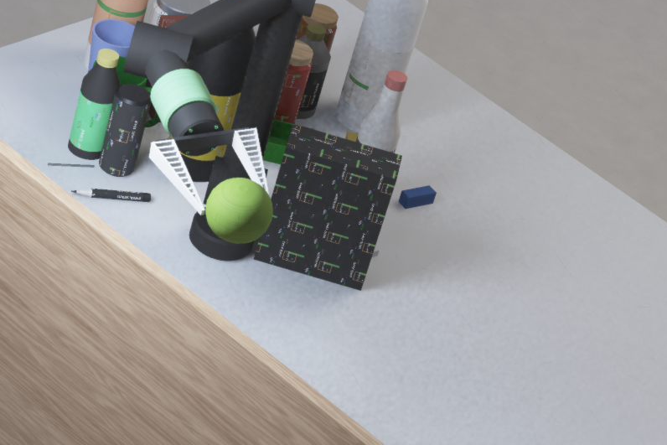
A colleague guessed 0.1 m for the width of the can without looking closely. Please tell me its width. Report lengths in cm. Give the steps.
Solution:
Distance from the camera ≈ 350.5 cm
Endpoints: (107, 126), (142, 134)
Size in the image = √((142 − 107)² + (134 − 126)²) = 36 px
Focal length ≈ 2440 px
Actual size = distance from the camera × size in the image / focal length = 350.5 × 36 / 2440 = 5.2 cm
